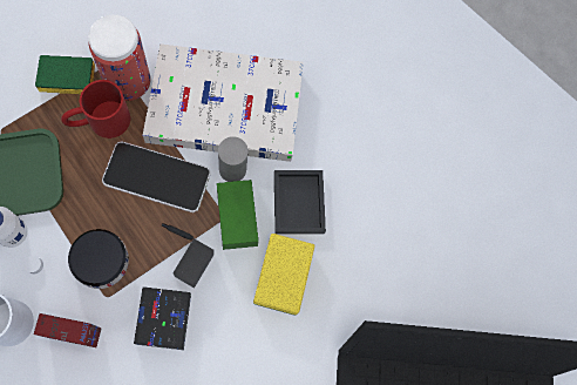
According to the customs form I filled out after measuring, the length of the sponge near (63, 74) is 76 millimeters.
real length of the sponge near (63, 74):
76 millimeters
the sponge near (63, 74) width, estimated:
52 millimeters
